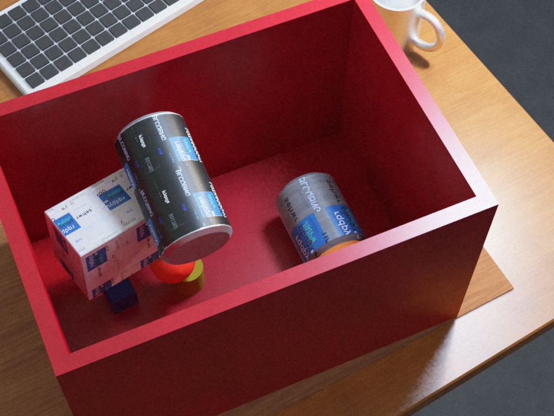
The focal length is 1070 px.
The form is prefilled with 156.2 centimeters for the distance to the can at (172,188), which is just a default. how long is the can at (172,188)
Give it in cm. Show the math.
Distance from the camera ≈ 92.7 cm
Opposite edges: (140, 117), (202, 257)
Size in the image = √((202 - 140)² + (257 - 117)²) = 153 px
Physical size = distance from the camera · size in the image / focal length = 92.7 · 153 / 1070 = 13.3 cm
